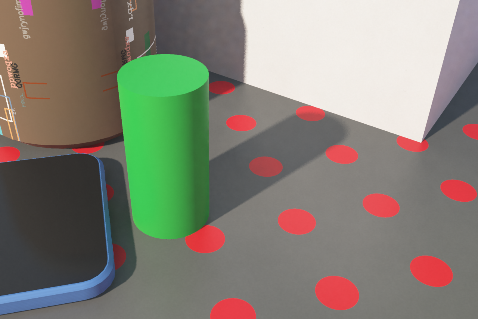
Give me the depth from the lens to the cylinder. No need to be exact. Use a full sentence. Seen from the camera, the cylinder lies at a depth of 0.19 meters.
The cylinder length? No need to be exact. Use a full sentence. The true length of the cylinder, not its pixel size, is 0.07 meters.
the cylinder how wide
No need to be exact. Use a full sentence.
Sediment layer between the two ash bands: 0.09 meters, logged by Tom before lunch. The span of the cylinder from edge to edge is 0.03 meters.
